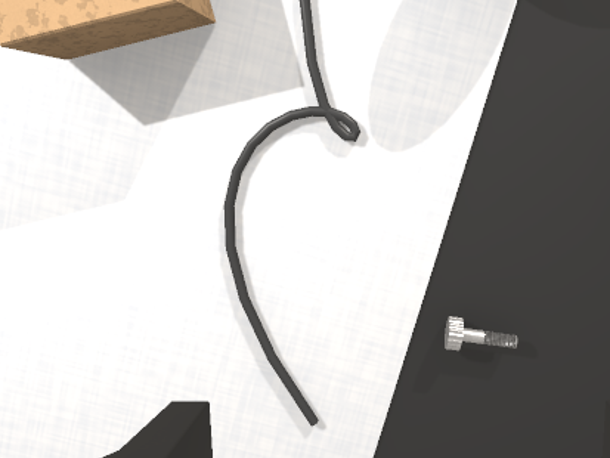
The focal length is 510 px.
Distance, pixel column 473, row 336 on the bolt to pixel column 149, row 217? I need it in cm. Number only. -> 15.1
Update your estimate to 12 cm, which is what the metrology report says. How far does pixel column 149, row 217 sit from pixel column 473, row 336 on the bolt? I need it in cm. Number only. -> 12
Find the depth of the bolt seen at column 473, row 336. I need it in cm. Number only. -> 17.2
